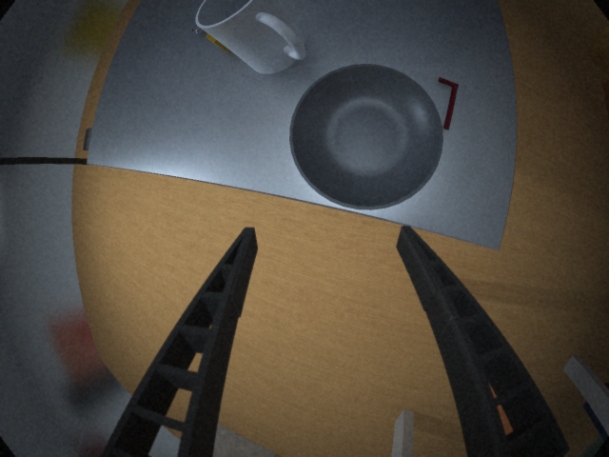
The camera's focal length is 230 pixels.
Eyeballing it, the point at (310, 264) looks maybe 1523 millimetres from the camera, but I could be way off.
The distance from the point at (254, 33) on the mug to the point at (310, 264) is 1019 millimetres.
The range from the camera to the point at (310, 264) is 1104 millimetres.
